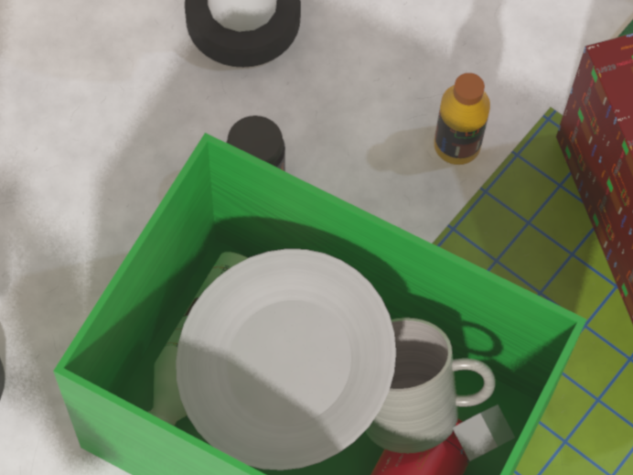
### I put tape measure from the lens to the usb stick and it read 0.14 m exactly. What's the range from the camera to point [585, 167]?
Relative to the camera, point [585, 167] sits at a depth of 1.7 m.

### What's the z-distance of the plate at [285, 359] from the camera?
Seen from the camera, the plate at [285, 359] lies at a depth of 1.5 m.

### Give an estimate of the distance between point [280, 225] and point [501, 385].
The Euclidean distance from point [280, 225] to point [501, 385] measures 0.3 m.

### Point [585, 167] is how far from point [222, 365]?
Going straight from point [222, 365] to point [585, 167] covers 0.4 m.

